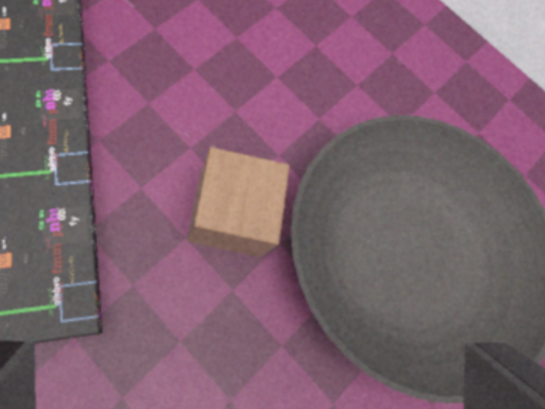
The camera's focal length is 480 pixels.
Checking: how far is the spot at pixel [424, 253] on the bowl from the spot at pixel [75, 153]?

20.6 centimeters

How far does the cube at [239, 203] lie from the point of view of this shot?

23.9 centimeters

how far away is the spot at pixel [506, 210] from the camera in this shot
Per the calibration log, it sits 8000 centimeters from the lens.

About 30.3 centimeters, going by the photo. Is 8000 centimeters a typo?

